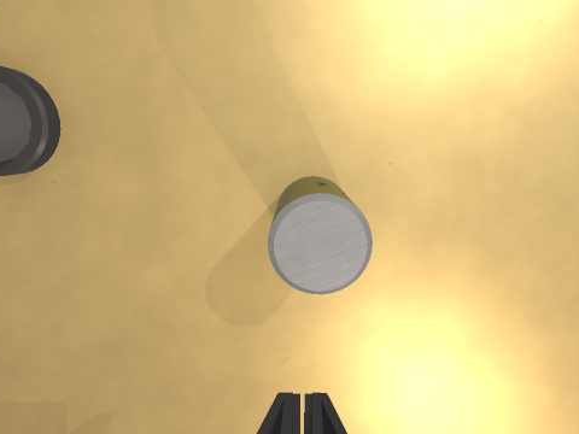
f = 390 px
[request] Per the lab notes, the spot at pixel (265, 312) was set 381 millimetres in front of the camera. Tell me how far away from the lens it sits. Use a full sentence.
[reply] Relative to the camera, the spot at pixel (265, 312) sits at a depth of 381 millimetres.
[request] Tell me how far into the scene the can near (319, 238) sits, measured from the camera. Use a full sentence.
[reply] Seen from the camera, the can near (319, 238) lies at a depth of 240 millimetres.
